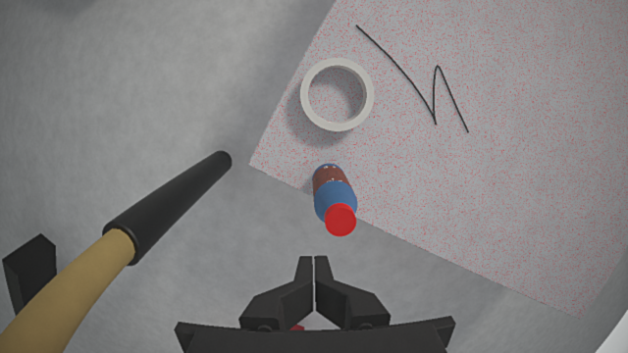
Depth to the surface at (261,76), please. ~97.4 cm
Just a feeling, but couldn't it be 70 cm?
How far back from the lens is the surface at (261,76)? ~97.4 cm
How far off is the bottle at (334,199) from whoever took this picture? ~27.9 cm
